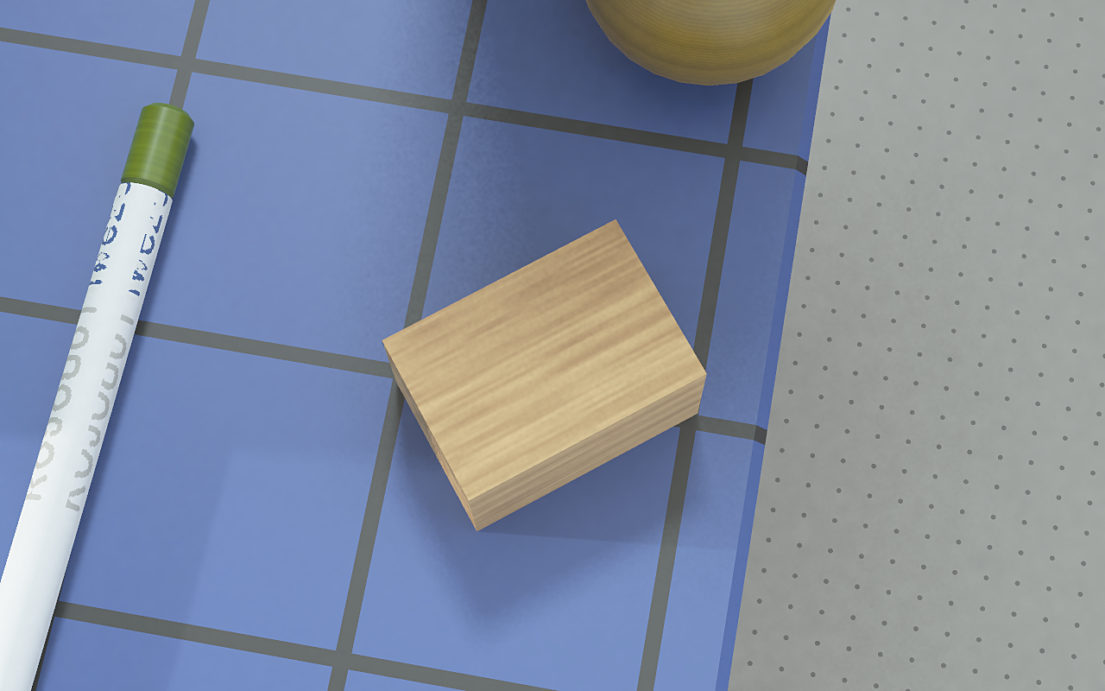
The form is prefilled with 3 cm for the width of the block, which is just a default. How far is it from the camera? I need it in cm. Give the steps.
Actual size ≈ 4.1 cm
Edge pixels: (426, 437), (668, 308)
Size in the image = √((668 − 426)² + (437 − 308)²) = 274 px
Focal length ≈ 1930 px
Depth = focal length × actual size / size in the image = 1930 × 4.1 / 274 = 28.9 cm
